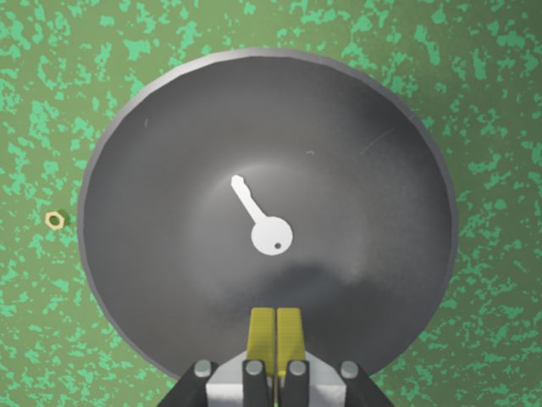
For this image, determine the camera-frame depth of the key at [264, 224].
Close to 16.2cm.
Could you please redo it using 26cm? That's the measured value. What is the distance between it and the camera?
Depth: 26cm.
